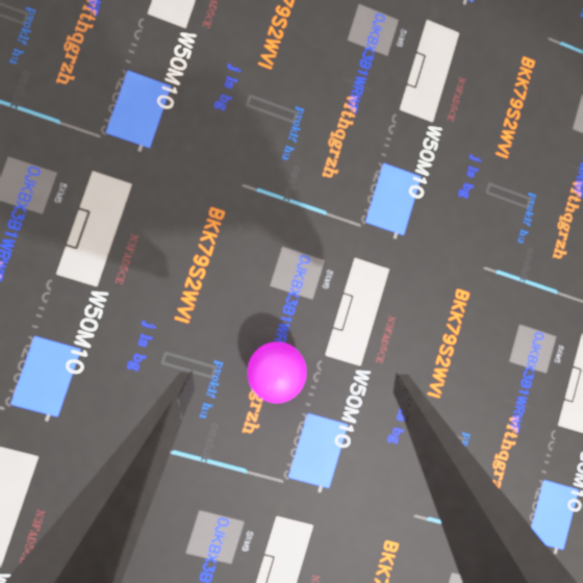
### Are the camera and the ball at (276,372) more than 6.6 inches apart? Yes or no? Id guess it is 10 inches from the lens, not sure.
Yes.

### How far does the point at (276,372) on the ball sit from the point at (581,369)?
The segment joining the point at (276,372) on the ball and the point at (581,369) has a length of 10.1 inches.

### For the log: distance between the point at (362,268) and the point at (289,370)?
A string stretched from the point at (362,268) to the point at (289,370) would measure 3.9 inches.

